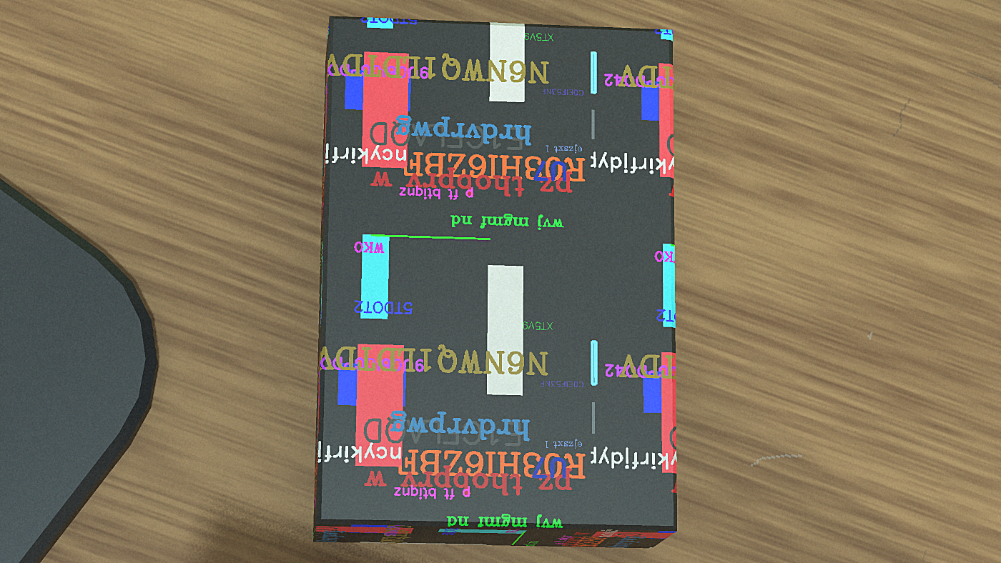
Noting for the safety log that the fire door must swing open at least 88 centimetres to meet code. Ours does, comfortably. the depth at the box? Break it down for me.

Actual size ~ 6.5 cm
Opposite edges: (319, 278), (674, 285)
Size in the image = sqrt((674 - 319)**2 + (285 - 278)**2) = 355 px
Focal length ~ 2330 px
Distance = focal length * actual size / size in the image = 2330 * 6.5 / 355 = 42.7 cm
